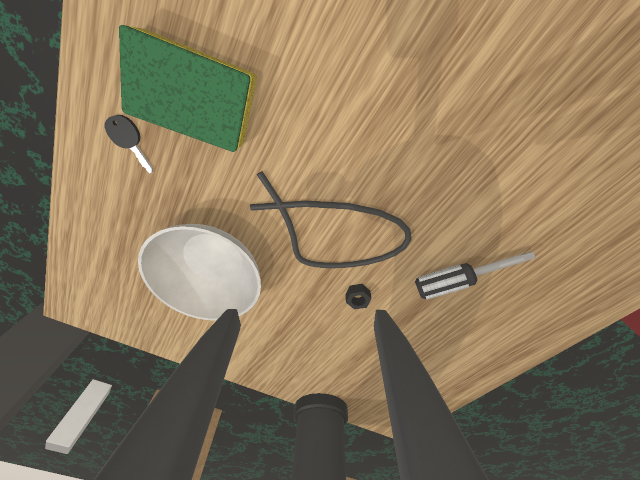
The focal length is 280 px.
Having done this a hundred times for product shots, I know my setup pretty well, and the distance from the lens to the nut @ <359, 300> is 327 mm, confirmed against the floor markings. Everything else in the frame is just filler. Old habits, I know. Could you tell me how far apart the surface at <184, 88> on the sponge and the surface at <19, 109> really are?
1291 mm
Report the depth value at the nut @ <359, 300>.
327 mm
